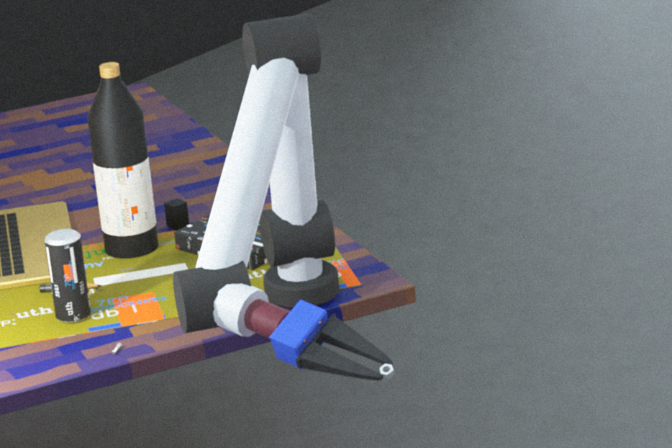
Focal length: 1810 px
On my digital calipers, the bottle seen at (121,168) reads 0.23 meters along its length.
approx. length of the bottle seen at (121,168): 0.23 meters
